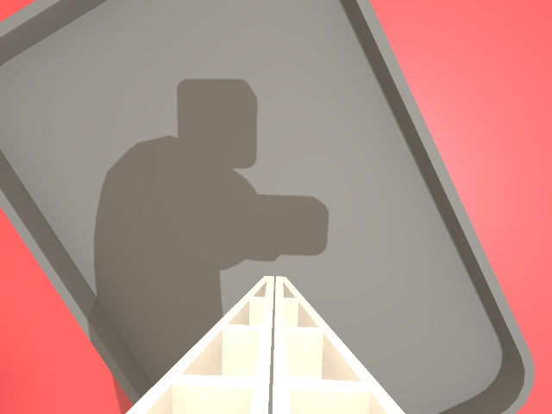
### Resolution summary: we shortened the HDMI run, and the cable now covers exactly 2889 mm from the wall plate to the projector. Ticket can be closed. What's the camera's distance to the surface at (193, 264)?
163 mm

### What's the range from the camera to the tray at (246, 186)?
158 mm

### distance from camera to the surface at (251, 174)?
157 mm

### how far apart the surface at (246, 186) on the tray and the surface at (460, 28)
138 mm

